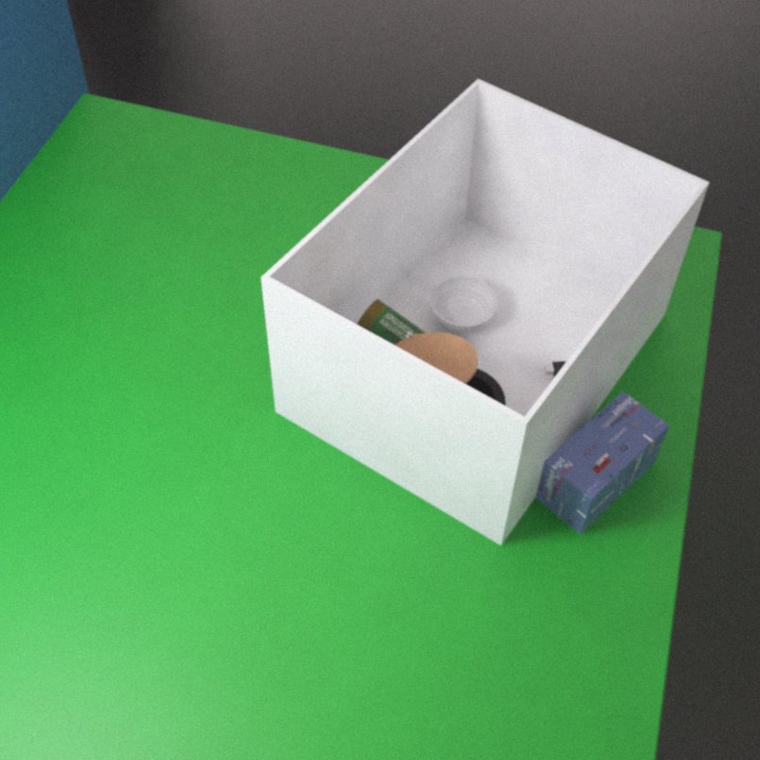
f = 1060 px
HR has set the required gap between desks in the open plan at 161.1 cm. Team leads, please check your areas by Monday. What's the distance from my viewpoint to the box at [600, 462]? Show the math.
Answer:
Physical size ≈ 15.1 cm
Opposite edges: (550, 509), (650, 412)
Size in the image = √((650 - 550)² + (509 - 412)²) = 139 px
Depth = focal length × physical size / size in the image = 1060 × 15.1 / 139 = 115.2 cm
